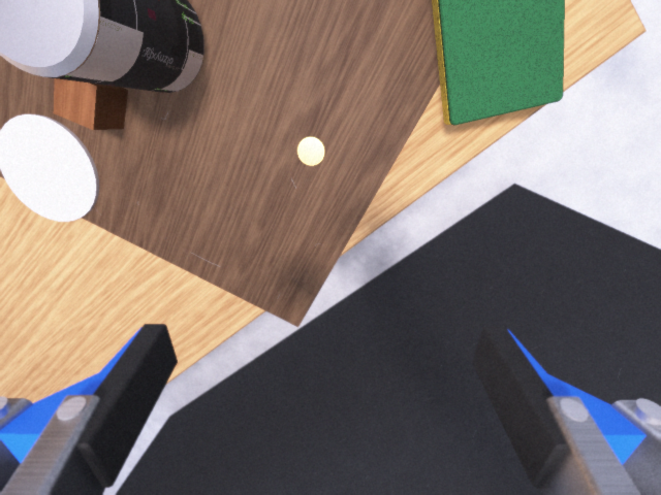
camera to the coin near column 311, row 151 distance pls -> 26.5 centimetres
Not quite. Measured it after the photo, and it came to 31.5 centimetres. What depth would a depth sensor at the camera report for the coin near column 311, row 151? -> 31.5 centimetres
